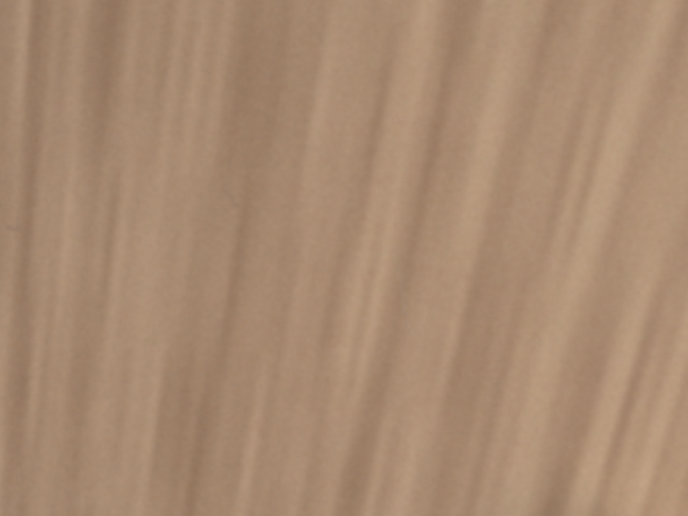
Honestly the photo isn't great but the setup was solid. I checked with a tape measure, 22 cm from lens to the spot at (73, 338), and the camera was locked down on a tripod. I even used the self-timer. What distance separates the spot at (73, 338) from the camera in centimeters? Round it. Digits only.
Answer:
22
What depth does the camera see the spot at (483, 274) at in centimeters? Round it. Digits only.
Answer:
19
